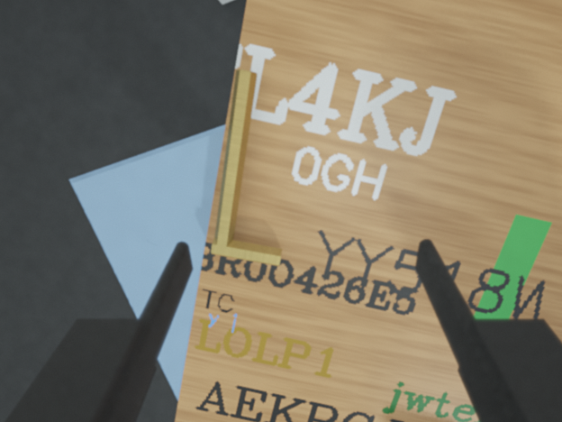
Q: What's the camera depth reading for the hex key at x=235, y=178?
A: 0.158 m from the camera.
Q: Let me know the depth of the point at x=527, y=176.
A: I'd say 0.159 m.
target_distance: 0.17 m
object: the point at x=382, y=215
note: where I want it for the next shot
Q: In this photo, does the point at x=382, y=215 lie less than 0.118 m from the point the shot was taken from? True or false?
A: False
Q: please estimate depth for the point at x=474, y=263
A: Close to 0.171 m.
